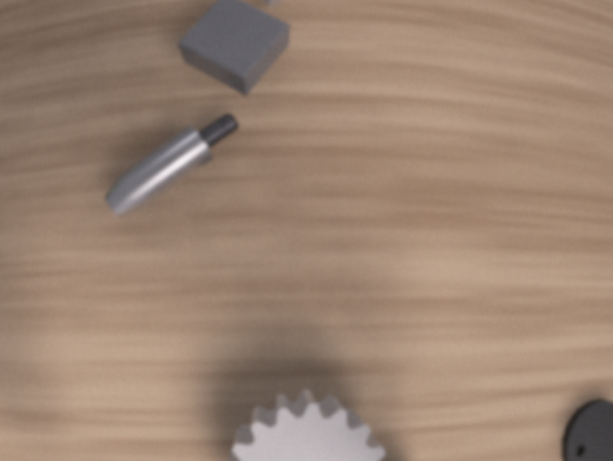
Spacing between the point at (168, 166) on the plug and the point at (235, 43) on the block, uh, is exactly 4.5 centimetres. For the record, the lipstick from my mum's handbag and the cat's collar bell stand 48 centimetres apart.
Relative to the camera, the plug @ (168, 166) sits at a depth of 13 centimetres.
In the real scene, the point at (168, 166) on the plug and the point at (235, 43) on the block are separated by 4.5 centimetres, point to point.
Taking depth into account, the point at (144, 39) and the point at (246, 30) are 4 centimetres apart.
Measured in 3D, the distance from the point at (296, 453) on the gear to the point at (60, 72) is 14.9 centimetres.
